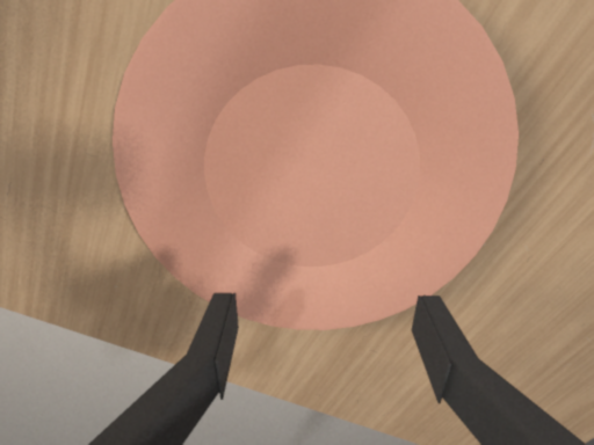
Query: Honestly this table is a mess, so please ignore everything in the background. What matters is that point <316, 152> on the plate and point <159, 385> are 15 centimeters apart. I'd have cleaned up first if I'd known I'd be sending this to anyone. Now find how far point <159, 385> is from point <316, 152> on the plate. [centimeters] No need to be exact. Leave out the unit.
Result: 15
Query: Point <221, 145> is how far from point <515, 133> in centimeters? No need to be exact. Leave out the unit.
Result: 16
